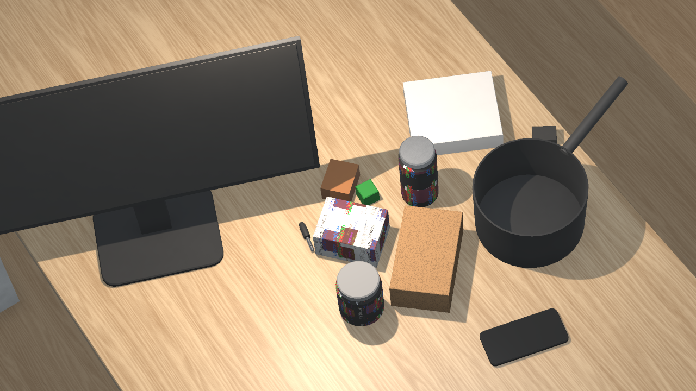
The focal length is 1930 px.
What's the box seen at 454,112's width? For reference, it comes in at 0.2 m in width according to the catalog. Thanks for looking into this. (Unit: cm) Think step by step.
Actual size ~ 20.0 cm (your figure)
Answer: 20.0 cm
